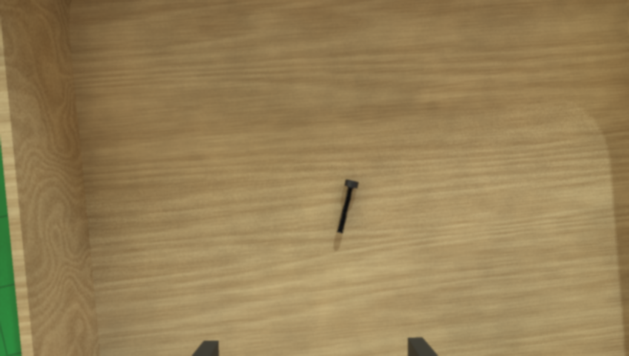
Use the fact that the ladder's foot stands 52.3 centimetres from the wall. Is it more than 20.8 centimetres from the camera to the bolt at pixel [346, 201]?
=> No
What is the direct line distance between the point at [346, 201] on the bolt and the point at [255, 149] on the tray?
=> 4.3 centimetres
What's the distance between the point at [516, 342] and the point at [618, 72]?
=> 12.5 centimetres
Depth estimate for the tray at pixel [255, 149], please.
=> 17.3 centimetres
